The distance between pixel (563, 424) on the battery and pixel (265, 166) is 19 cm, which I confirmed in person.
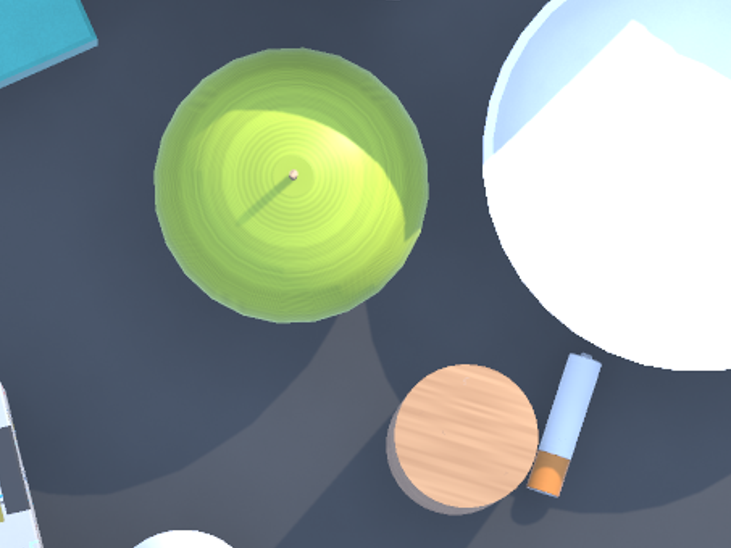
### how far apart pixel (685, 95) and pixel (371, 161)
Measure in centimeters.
17

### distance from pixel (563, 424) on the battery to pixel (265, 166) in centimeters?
19

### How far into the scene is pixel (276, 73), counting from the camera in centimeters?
293

